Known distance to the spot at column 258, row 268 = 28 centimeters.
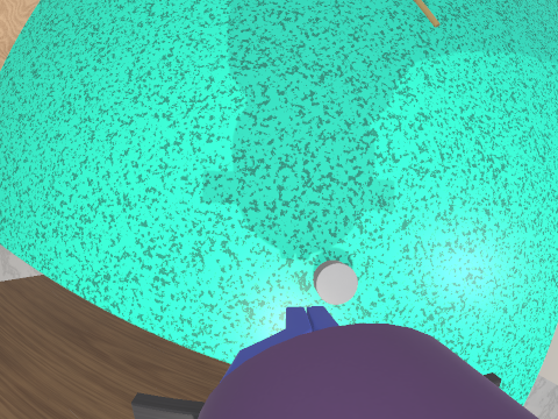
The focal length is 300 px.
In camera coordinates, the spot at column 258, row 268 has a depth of 28 centimeters.
